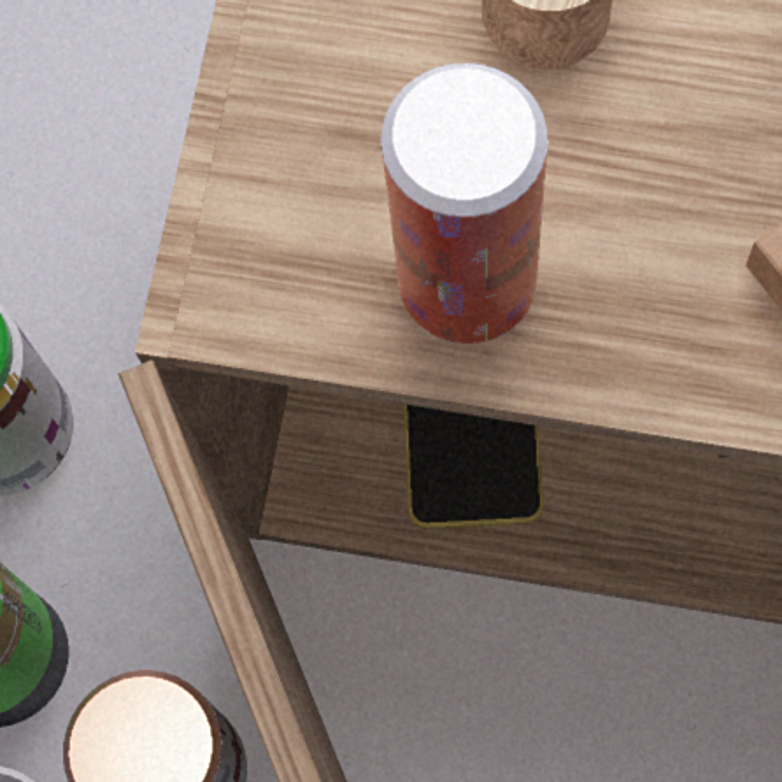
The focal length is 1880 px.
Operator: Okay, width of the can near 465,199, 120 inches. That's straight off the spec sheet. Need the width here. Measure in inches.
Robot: 120 inches can't be right. It looks like about 2 inches.
